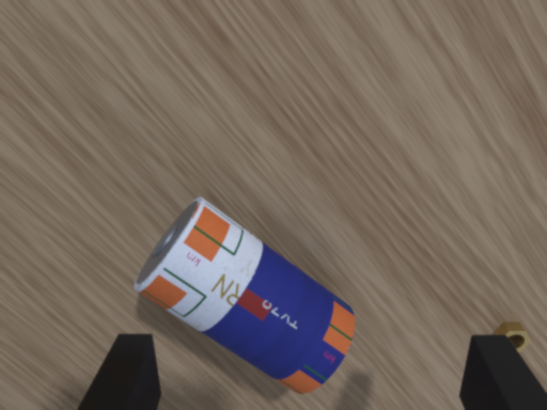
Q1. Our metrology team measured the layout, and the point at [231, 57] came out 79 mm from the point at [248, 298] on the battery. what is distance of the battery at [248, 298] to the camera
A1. 159 mm

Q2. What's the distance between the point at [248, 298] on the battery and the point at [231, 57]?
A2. 79 mm

